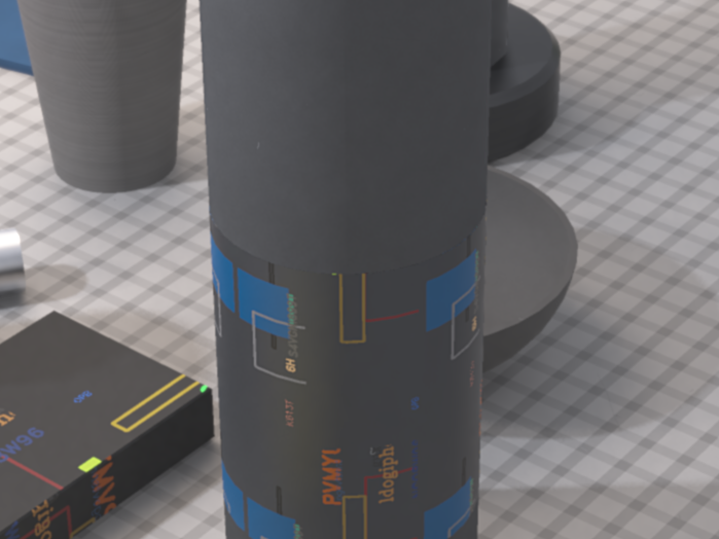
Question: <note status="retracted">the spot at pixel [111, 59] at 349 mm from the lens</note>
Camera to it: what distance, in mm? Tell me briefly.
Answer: Close to 1007 mm.

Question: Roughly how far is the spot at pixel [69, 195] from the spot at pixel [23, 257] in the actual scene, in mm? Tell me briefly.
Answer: About 52 mm apart.

